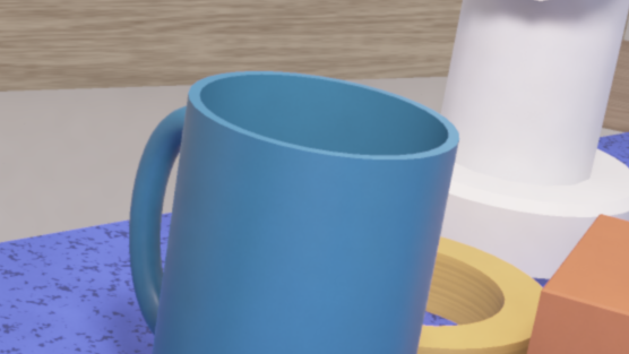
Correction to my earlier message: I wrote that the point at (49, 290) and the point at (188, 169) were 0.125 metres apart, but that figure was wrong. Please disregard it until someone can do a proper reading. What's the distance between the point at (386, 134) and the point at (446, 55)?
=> Around 3.498 metres.
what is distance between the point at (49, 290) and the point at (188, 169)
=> Around 0.168 metres.
